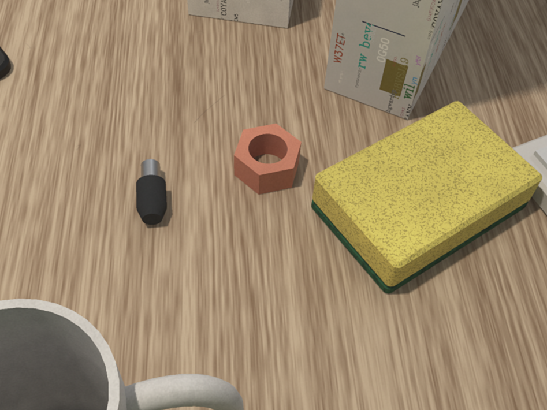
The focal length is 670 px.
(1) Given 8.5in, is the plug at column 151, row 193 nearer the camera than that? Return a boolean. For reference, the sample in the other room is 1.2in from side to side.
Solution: False.
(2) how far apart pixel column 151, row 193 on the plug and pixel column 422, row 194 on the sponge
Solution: Approx. 5.3in.
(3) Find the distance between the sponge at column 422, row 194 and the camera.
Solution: Approx. 12.8in.
